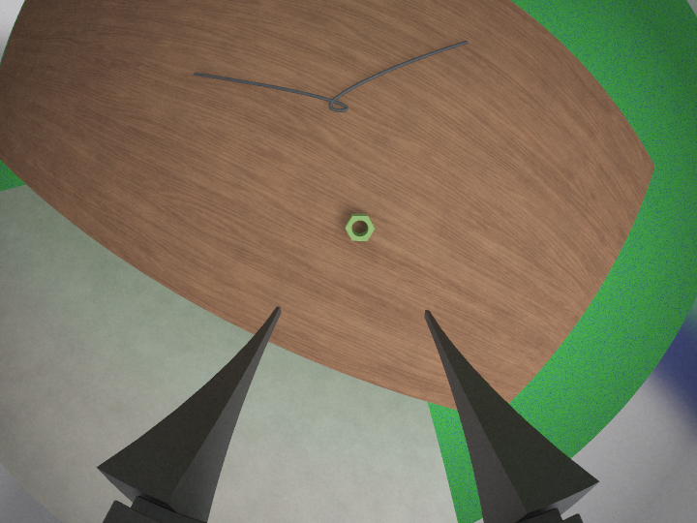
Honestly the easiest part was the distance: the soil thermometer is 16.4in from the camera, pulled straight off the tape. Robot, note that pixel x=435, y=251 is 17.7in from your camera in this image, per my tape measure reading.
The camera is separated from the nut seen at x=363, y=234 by 16.8in.
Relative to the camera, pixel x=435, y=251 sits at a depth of 17.7in.
